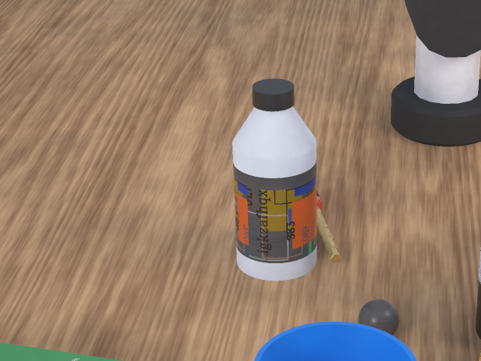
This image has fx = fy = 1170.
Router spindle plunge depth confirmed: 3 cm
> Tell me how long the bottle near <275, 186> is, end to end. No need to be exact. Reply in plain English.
Along its longest axis, the bottle near <275, 186> measures 15 cm.
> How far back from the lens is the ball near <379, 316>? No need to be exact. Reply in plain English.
The depth of the ball near <379, 316> is 77 cm.
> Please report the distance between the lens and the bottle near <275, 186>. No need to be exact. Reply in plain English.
The bottle near <275, 186> sits 83 cm from the camera.
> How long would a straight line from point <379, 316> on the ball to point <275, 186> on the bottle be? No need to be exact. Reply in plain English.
The distance from point <379, 316> on the ball to point <275, 186> on the bottle is 12 cm.
